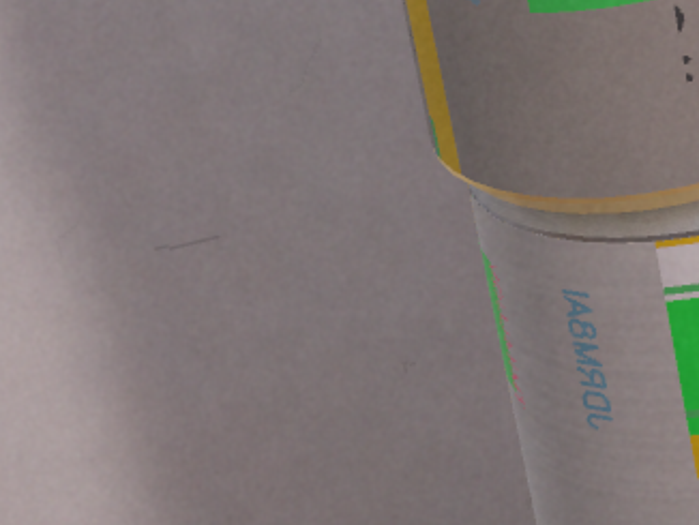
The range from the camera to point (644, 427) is 65.7 centimetres.
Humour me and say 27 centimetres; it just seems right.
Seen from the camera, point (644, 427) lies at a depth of 65.7 centimetres.
